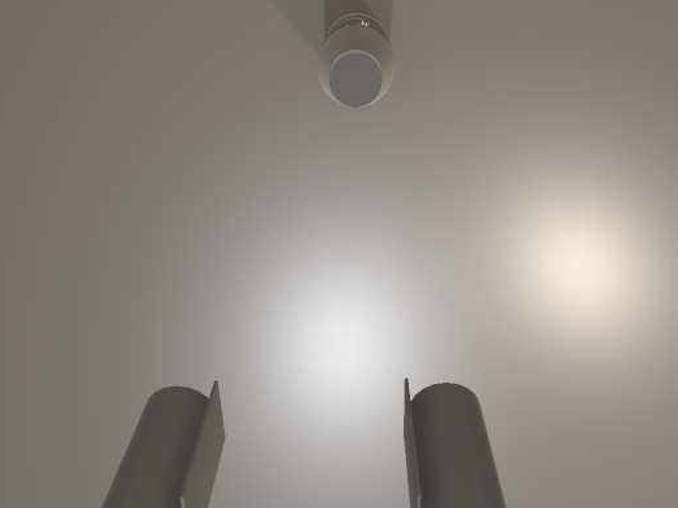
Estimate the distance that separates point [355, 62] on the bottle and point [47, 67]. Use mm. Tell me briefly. Straight line: 268 mm.
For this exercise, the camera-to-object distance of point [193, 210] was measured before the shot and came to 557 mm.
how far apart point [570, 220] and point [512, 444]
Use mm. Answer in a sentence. I get 235 mm.
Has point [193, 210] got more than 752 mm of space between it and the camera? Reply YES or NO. NO
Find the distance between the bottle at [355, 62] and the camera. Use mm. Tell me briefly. 375 mm.
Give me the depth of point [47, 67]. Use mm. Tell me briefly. 512 mm.
